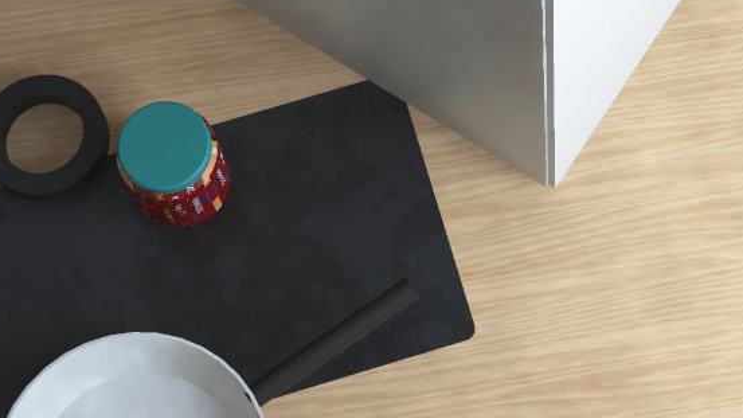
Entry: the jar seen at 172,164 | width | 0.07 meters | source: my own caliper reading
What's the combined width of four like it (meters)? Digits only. 0.28
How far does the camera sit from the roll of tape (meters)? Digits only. 1.71
